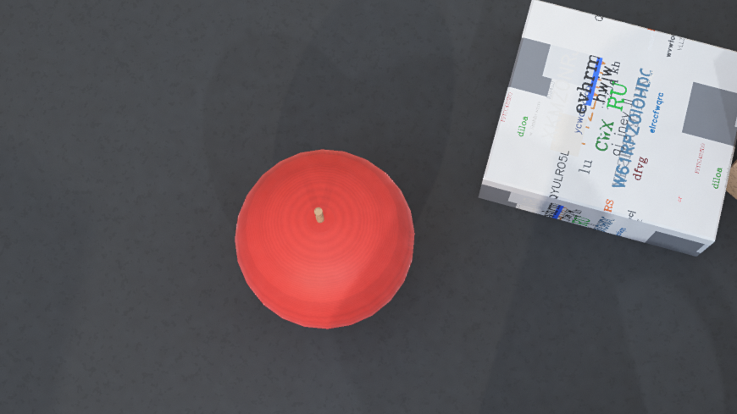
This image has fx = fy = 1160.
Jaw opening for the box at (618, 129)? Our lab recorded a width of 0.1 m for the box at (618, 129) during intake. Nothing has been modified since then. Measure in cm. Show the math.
Physical span = 10.0 cm (as stated)
No estimate is needed, so the answer is 10.0 cm.
